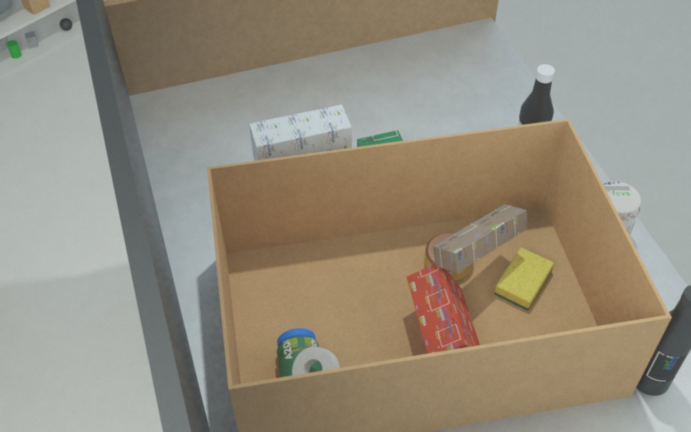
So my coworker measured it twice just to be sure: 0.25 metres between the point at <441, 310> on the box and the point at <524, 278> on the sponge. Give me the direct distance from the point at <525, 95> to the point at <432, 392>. It comes to 0.985 metres.
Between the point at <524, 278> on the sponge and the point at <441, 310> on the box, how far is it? It comes to 0.25 metres.
